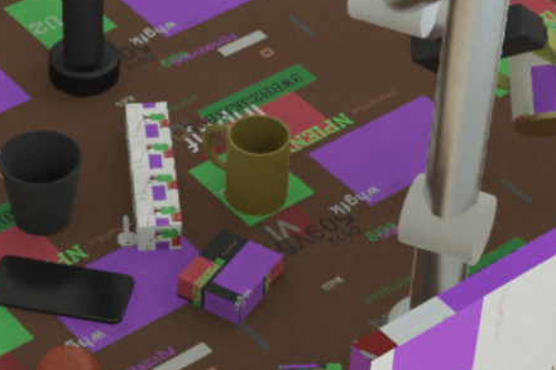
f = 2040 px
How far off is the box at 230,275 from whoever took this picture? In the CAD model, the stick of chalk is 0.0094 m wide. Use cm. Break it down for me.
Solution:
Physical span ≈ 8.2 cm
Endpoints: (193, 259), (265, 292)
Apparent span = √((265 - 193)² + (292 - 259)²) = 79 px
Distance = focal length × physical span / apparent span = 2040 × 8.2 / 79 = 211.7 cm
